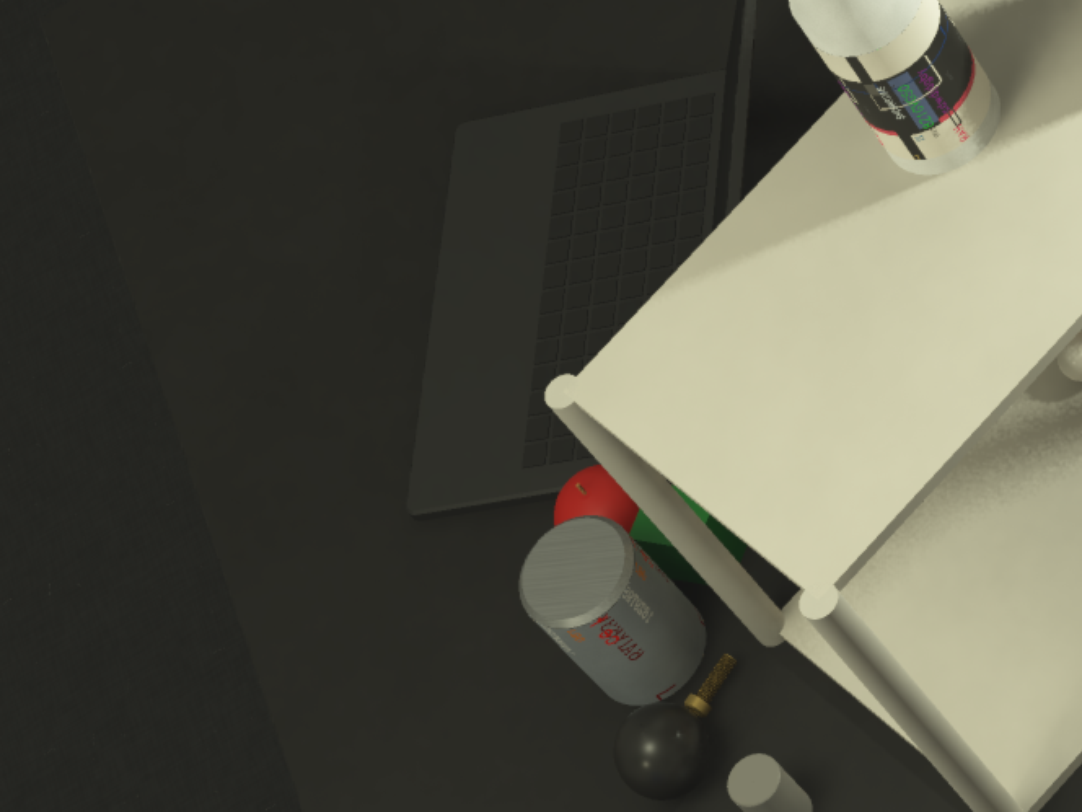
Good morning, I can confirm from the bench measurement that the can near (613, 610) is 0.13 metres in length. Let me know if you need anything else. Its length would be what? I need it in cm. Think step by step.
Real size: about 13.0 cm (as stated)
Answer: 13.0 cm
